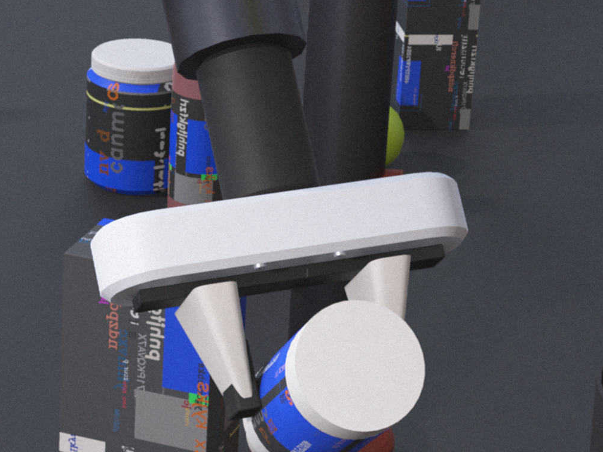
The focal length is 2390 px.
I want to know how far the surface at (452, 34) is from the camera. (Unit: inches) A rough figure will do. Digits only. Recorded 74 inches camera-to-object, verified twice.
74
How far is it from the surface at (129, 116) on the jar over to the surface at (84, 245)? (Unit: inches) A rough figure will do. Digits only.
18
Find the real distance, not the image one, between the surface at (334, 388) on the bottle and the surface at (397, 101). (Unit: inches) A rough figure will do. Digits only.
45
